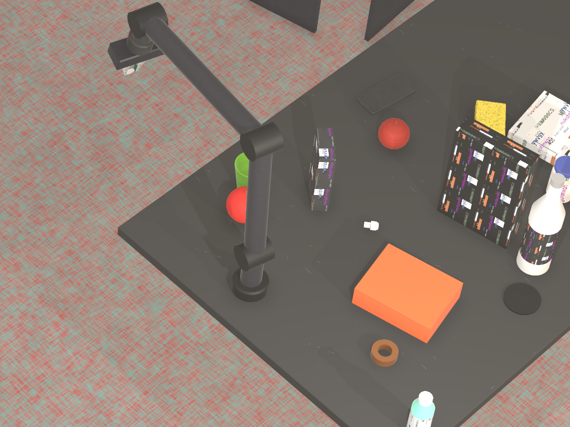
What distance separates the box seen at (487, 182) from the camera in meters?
4.7
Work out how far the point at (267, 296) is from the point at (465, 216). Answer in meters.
0.5
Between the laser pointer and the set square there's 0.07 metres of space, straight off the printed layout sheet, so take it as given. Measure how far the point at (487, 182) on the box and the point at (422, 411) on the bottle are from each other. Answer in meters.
0.59
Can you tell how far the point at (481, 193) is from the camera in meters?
4.74
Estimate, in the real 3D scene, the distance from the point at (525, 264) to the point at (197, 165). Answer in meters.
1.54
